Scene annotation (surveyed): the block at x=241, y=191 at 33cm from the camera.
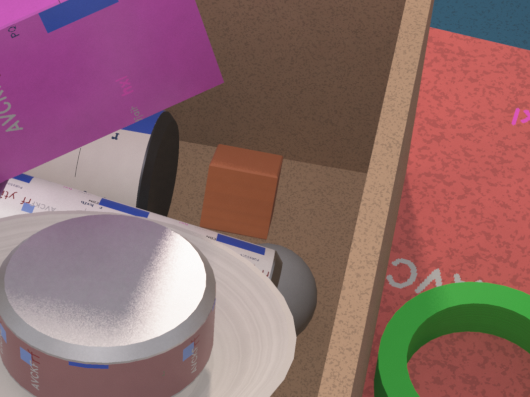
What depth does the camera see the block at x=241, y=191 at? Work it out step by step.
Depth = 33.0 cm (as stated)
So the depth is 33.0 cm.
